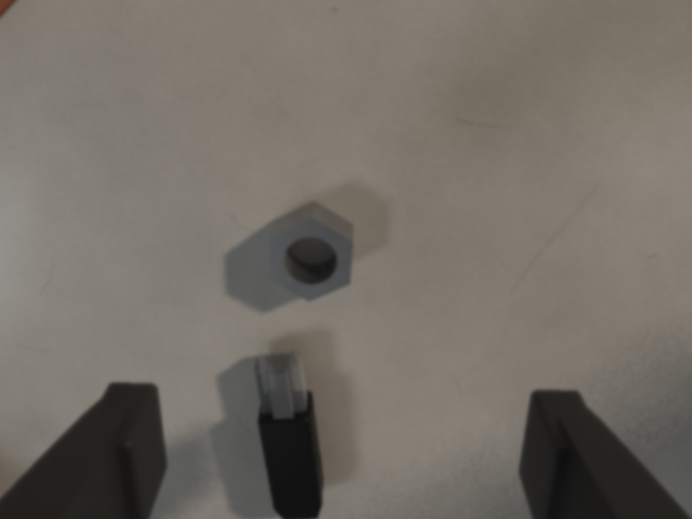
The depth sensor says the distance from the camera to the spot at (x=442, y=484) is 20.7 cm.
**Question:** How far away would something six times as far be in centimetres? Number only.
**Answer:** 124.2

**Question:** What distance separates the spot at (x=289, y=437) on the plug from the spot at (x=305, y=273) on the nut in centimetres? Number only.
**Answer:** 4.6

